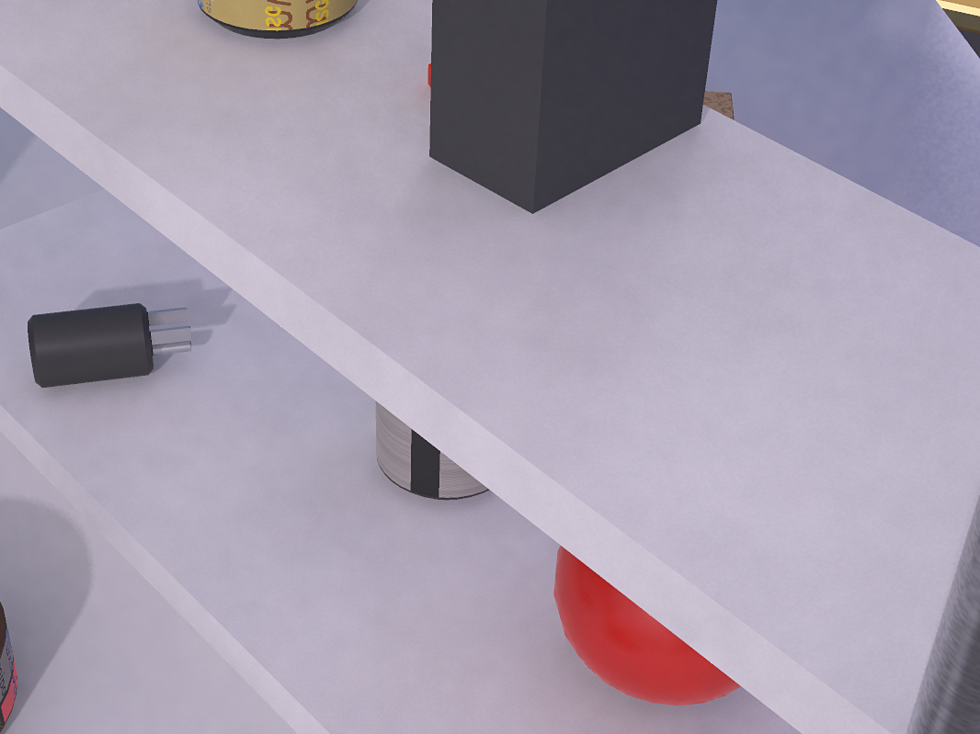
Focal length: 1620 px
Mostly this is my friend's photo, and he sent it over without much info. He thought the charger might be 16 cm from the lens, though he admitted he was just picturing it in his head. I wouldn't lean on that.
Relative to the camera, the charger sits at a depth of 63.5 cm.
